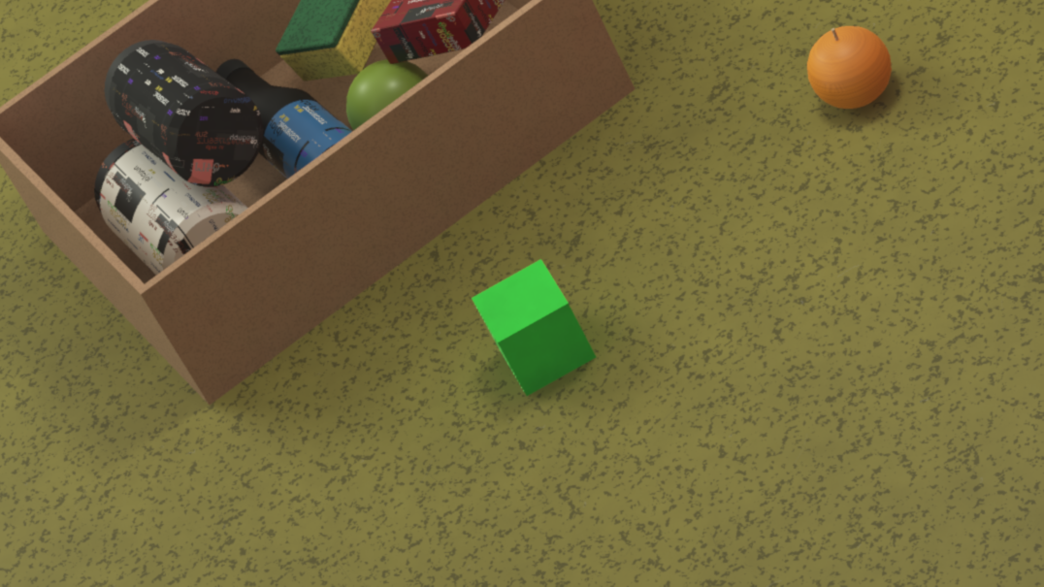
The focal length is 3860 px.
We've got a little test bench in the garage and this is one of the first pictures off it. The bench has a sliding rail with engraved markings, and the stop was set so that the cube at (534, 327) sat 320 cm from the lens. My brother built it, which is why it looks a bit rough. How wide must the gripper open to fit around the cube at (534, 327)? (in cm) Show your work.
Distance ≈ 320.0 cm (as stated)
Edge pixels: (499, 347), (570, 307)
Apparent size = sqrt((570 - 499)^2 + (347 - 307)^2) = 81 px
True size = distance * apparent size / focal length = 320.0 * 81 / 3860 = 6.7 cm
